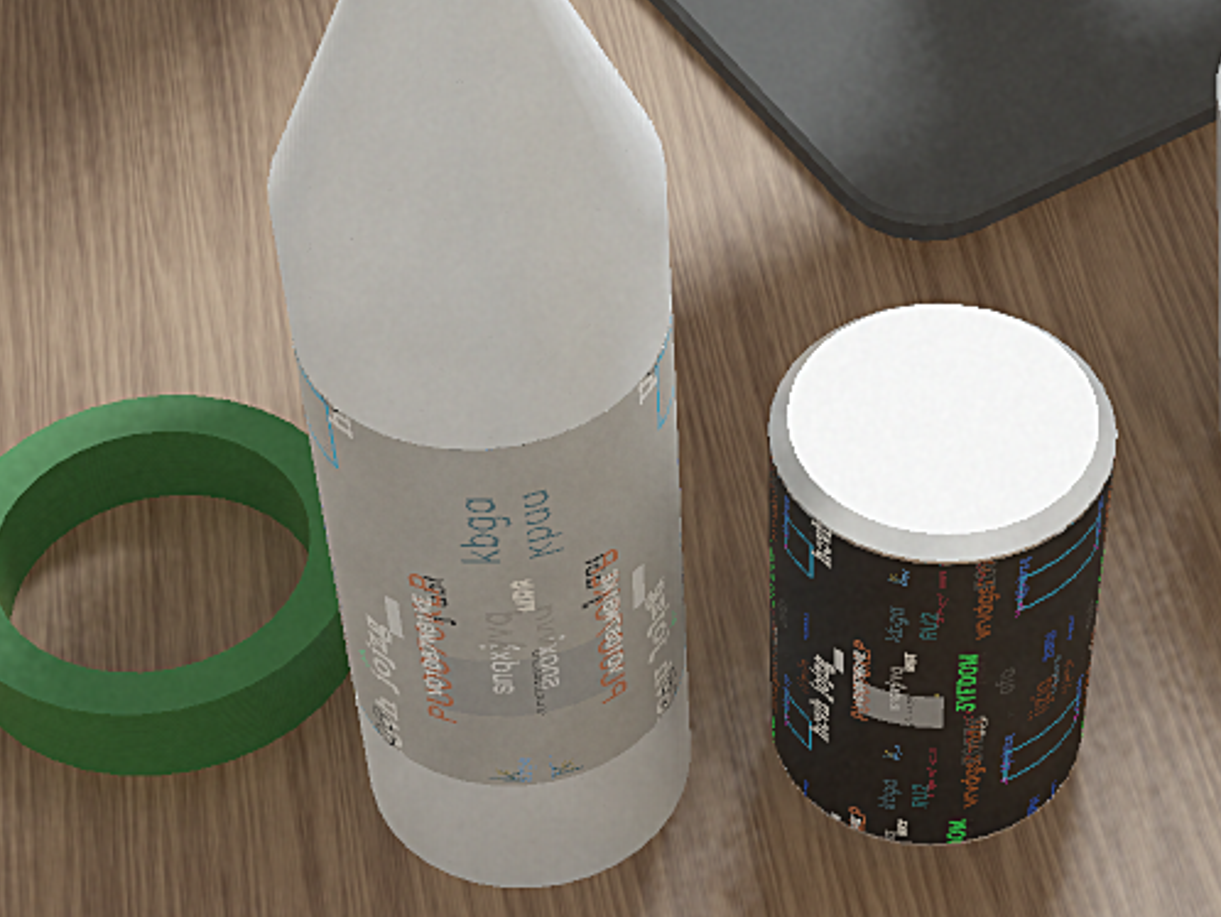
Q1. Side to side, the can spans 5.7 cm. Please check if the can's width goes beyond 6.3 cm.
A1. No

